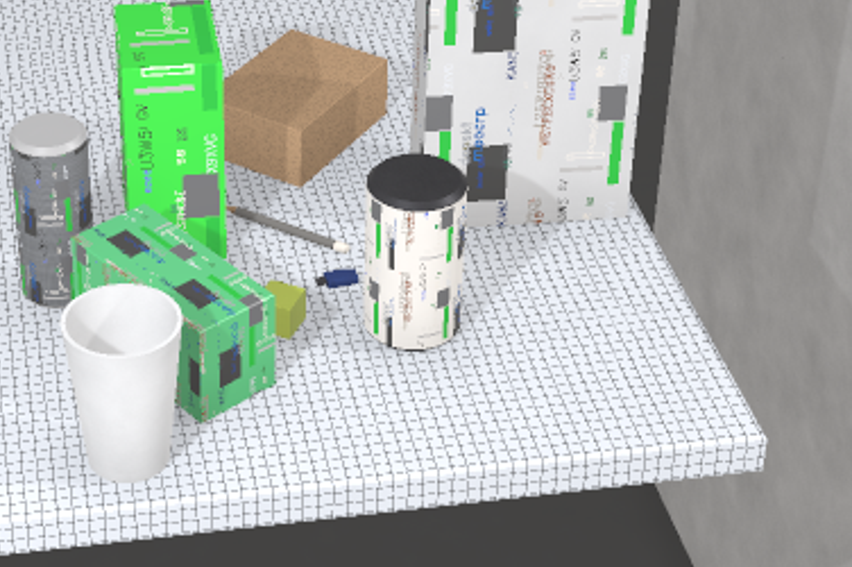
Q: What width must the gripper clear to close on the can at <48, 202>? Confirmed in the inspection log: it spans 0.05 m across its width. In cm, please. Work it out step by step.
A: Physical size: about 5.0 cm (your figure)
Answer: 5.0 cm
